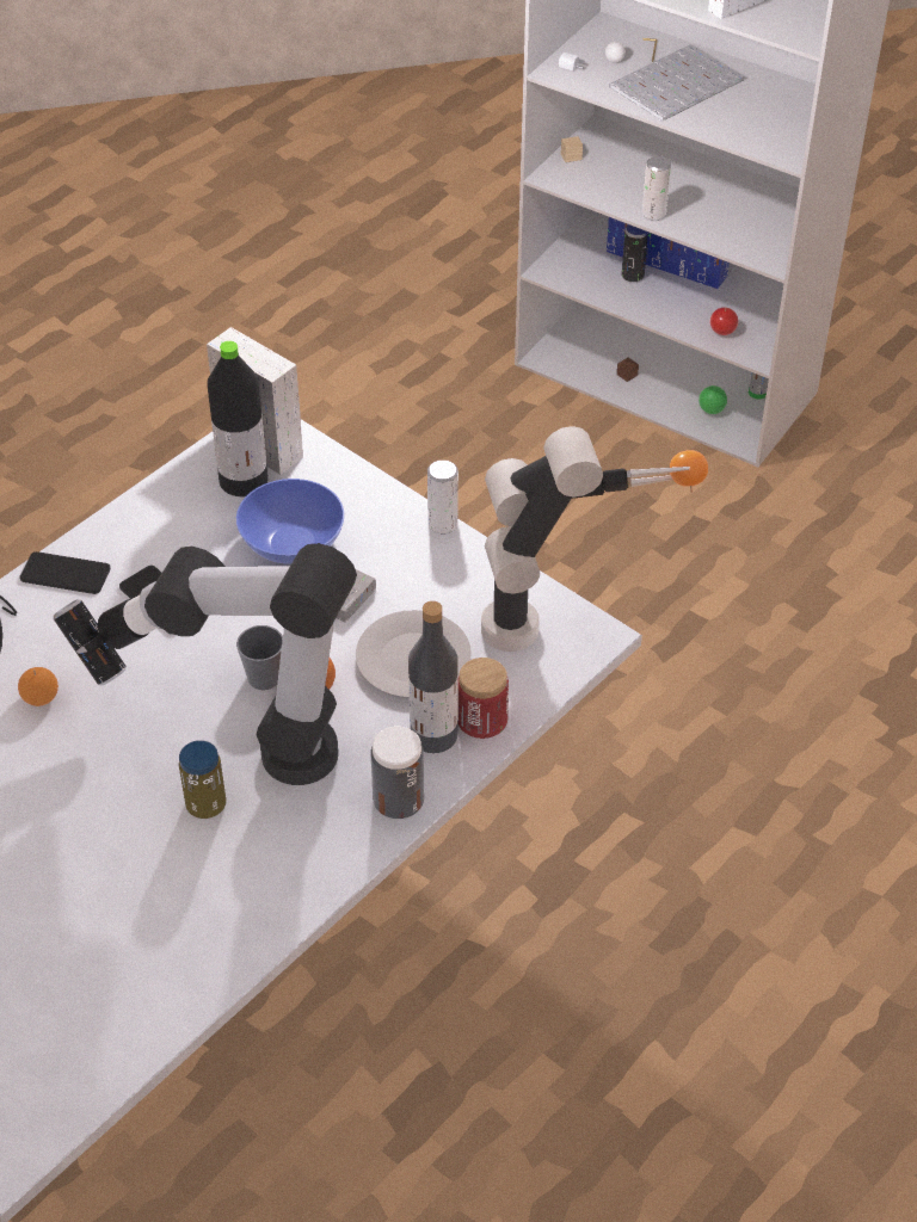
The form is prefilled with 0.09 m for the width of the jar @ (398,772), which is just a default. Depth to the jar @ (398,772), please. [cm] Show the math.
Real size: about 7.7 cm
Edges: (371, 772), (423, 772)
Size in the image = 423 - 371 = 52 px
Focal length: about 1950 px
Depth = focal length * real size / size in the image = 1950 * 7.7 / 52 = 288.8 cm
